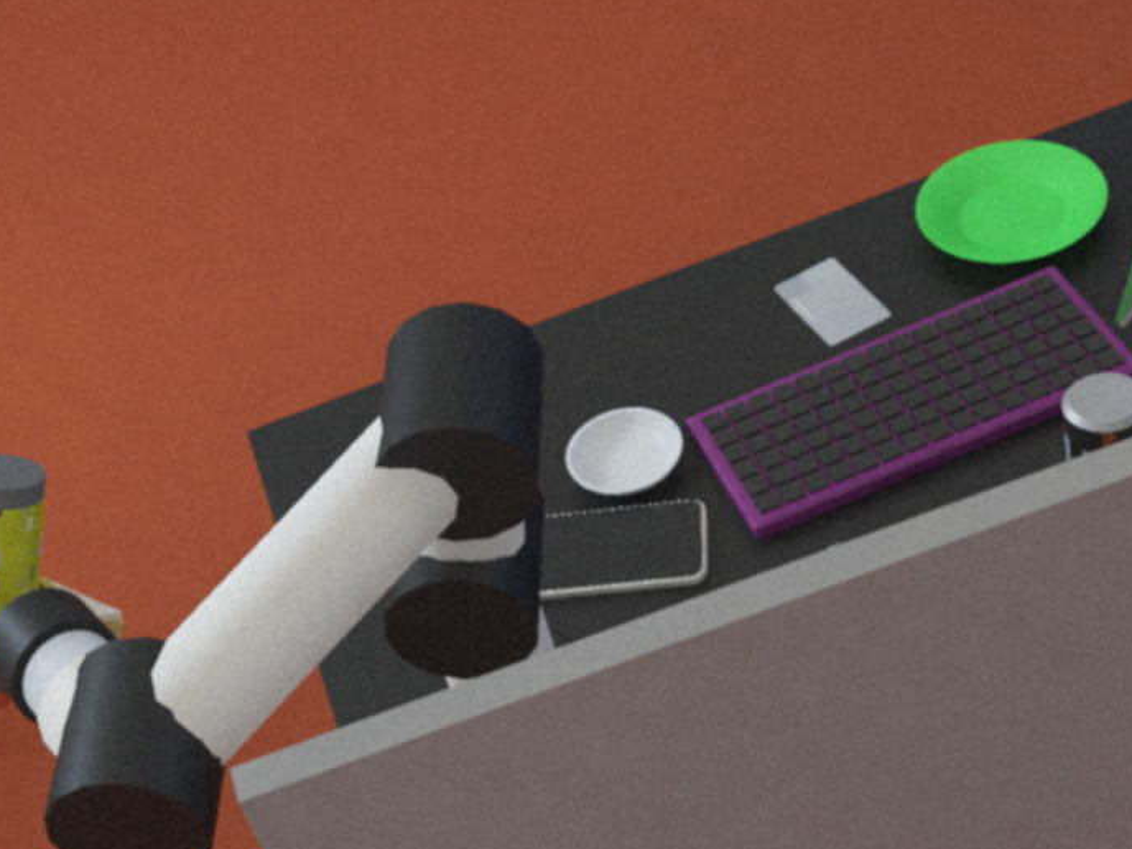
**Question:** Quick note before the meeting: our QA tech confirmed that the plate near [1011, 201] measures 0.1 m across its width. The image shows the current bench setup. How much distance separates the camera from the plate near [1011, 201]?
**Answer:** Approximately 1.35 m

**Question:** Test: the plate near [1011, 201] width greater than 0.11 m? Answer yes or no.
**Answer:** No

